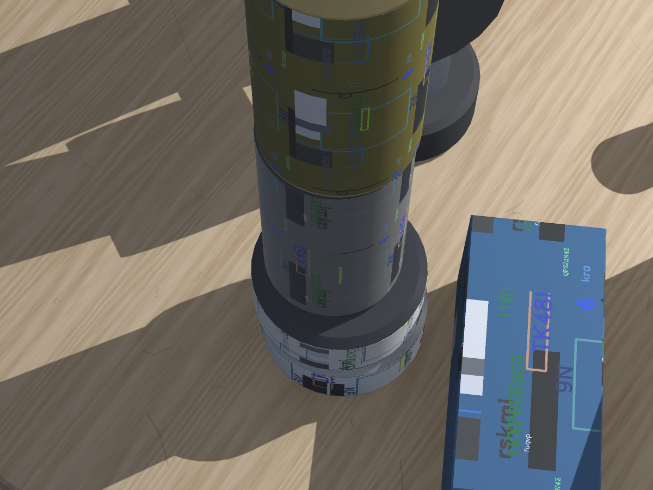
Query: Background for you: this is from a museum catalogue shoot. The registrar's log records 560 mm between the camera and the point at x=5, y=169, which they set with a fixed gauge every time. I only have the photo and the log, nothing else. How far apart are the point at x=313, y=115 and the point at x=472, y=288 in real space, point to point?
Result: 145 mm.
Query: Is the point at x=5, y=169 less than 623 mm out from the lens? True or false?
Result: True.
